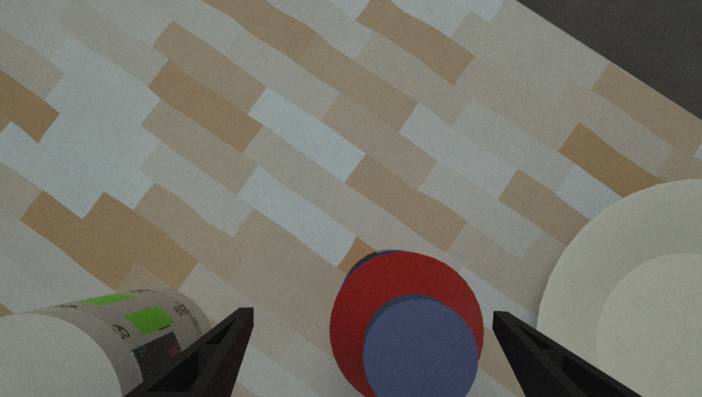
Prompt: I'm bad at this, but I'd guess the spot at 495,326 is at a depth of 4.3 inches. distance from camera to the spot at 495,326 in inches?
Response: Roughly 4.8 inches.

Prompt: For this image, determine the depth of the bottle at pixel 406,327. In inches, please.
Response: About 5 inches.

